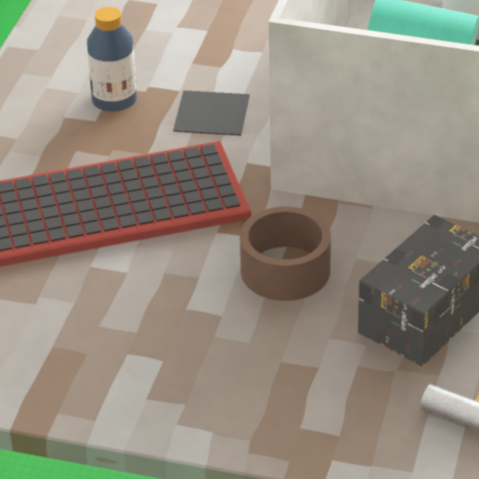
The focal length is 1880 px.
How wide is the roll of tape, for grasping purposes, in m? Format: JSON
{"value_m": 0.09}

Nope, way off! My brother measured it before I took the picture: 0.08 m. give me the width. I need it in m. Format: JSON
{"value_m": 0.08}

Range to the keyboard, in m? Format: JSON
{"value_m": 1.79}

